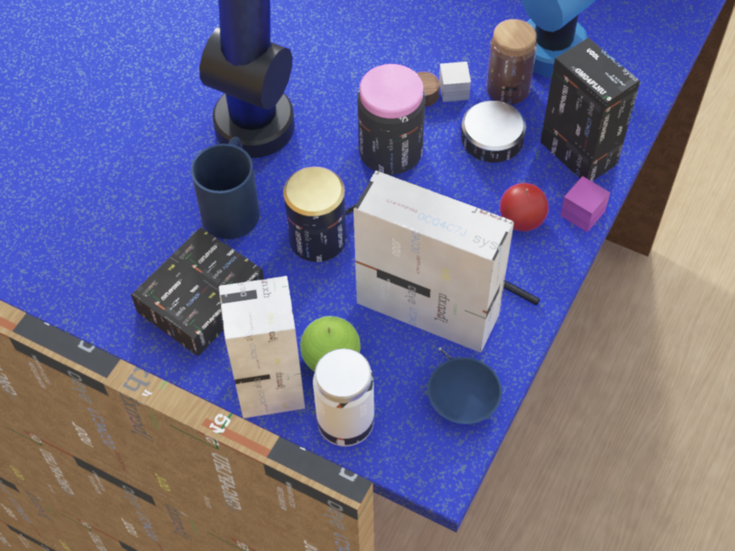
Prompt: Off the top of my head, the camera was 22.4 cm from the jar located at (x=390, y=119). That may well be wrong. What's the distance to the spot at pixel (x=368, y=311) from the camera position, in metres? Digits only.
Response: 1.483

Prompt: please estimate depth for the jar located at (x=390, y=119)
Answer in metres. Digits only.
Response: 1.498

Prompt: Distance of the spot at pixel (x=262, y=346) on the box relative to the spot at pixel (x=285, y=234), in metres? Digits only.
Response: 0.303

